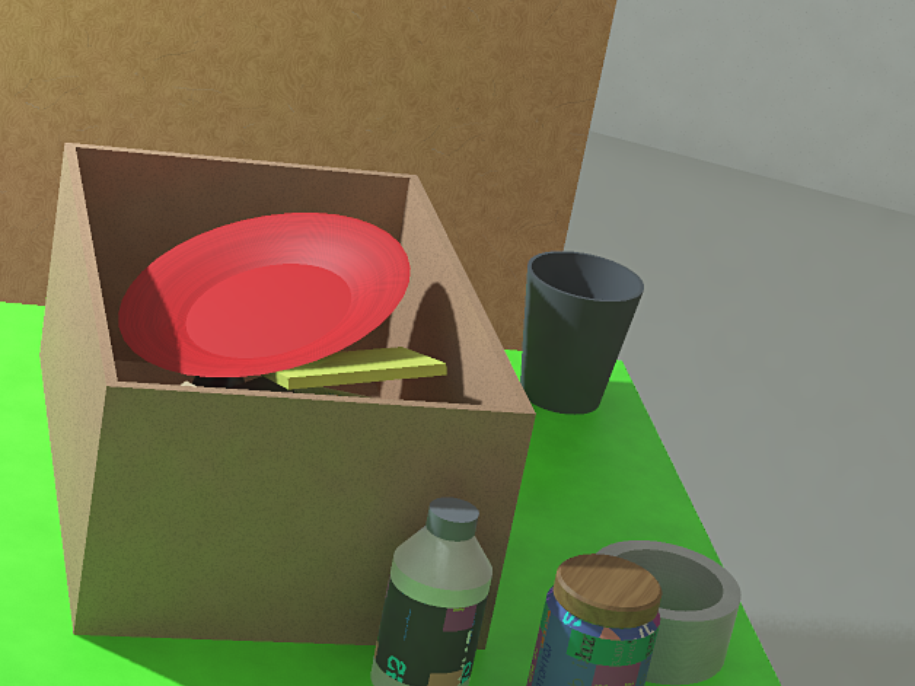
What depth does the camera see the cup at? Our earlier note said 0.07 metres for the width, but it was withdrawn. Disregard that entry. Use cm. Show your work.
Actual span ≈ 7.7 cm
Endpoints: (523, 328), (623, 337)
Apparent span = √((623 - 523)² + (337 - 328)²) = 100 px
Focal length ≈ 2420 px
Depth = focal length · actual span / apparent span = 2420 · 7.7 / 100 = 186.3 cm
